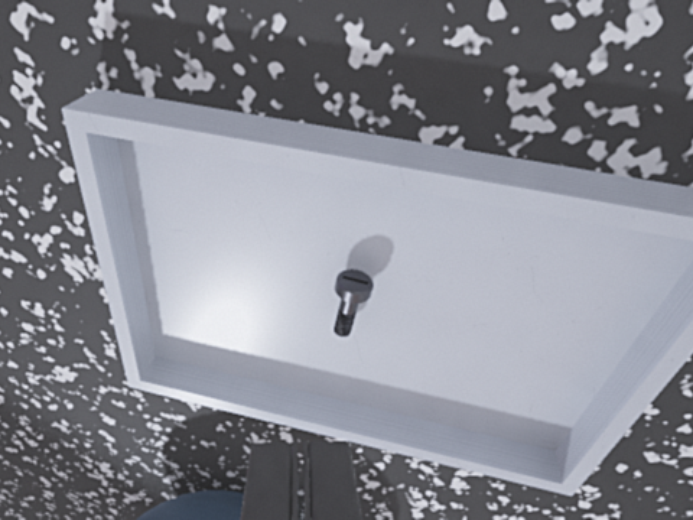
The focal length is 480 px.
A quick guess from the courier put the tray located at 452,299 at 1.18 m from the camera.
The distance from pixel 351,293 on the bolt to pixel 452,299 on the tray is 0.03 m.
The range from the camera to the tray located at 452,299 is 0.15 m.
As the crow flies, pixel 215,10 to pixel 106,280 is 0.09 m.
